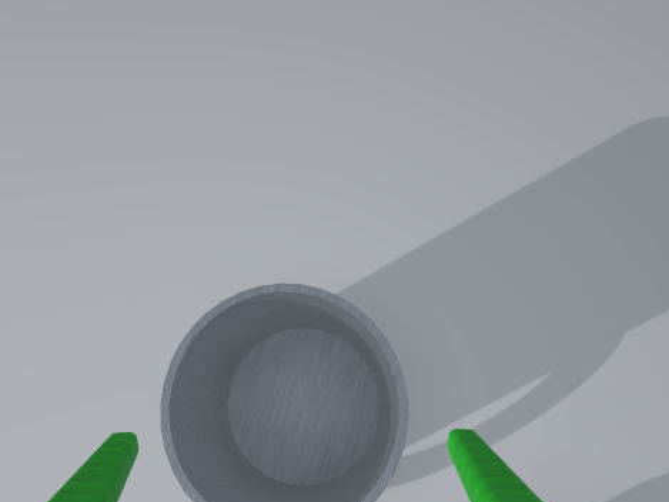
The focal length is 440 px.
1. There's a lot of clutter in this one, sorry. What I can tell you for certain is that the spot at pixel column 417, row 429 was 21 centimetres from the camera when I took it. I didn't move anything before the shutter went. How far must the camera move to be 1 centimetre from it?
20 centimetres
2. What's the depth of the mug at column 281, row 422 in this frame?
20.7 centimetres
